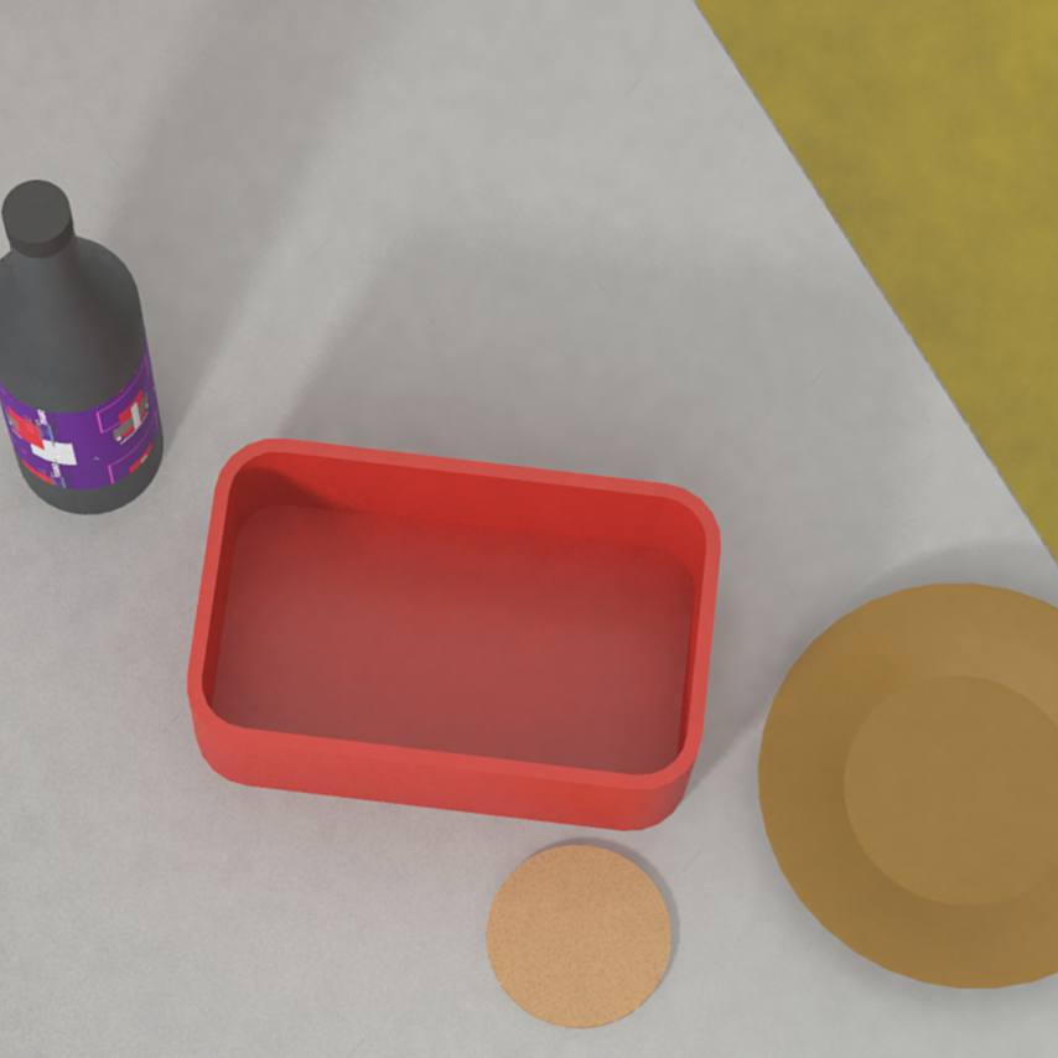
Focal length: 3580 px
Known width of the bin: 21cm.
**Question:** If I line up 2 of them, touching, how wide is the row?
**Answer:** 42cm

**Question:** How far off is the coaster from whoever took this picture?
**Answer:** 216cm

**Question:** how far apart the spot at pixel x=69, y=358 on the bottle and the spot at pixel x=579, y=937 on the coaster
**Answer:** 47cm

